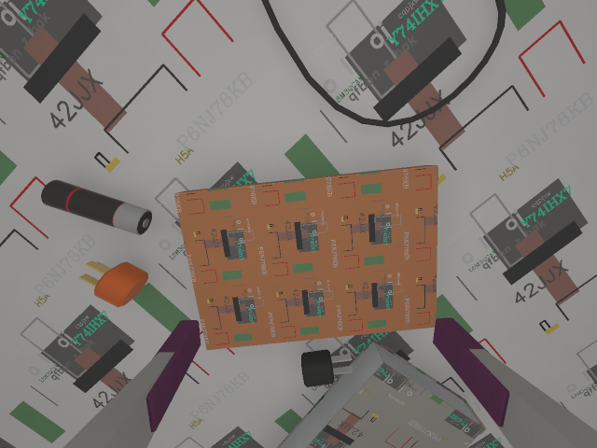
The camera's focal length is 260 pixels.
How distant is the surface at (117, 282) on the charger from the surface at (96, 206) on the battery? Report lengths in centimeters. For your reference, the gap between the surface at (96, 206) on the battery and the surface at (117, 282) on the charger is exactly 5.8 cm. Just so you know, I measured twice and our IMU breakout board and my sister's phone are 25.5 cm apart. 5.8 centimeters
